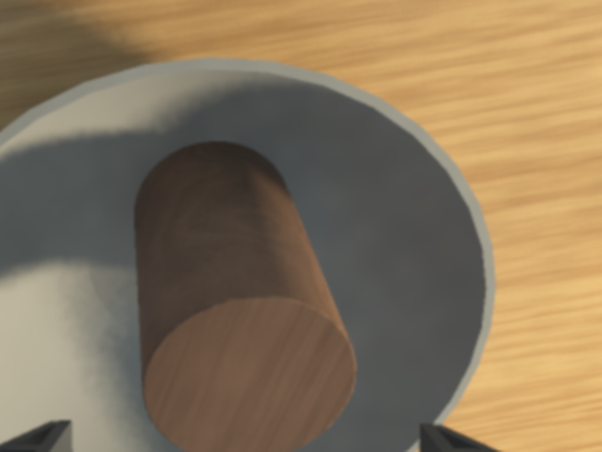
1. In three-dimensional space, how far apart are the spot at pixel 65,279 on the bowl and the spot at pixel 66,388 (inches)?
Around 1.6 inches, point to point.
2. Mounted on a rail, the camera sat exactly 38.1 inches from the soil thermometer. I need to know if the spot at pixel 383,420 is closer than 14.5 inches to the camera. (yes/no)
yes
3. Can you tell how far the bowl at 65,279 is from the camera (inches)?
Roughly 10.8 inches from the viewpoint.
